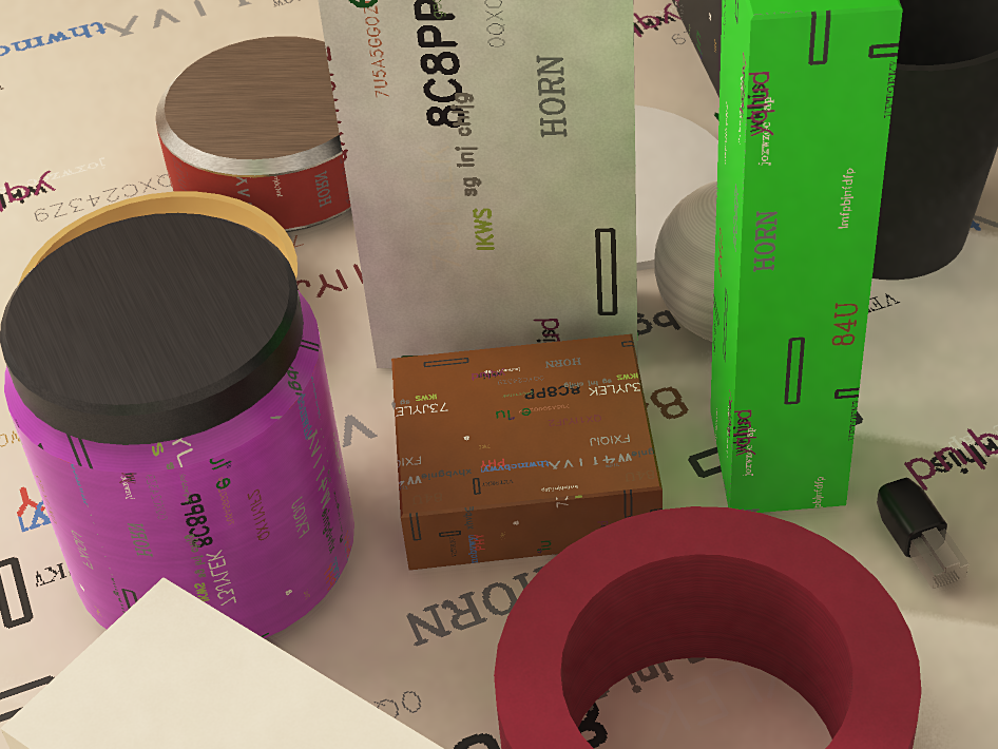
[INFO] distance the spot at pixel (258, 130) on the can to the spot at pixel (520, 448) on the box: 18.2 centimetres
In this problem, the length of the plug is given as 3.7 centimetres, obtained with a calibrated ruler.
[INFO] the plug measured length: 3.7 centimetres
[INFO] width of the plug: 1.5 centimetres
